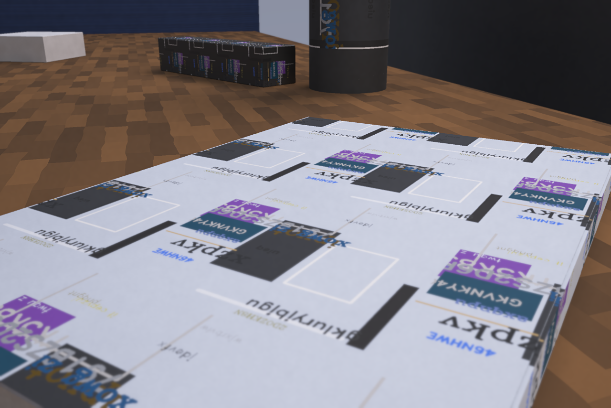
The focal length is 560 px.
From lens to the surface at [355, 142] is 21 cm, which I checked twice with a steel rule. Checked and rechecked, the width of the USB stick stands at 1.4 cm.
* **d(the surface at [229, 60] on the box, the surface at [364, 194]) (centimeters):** 31.4
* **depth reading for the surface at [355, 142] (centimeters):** 21
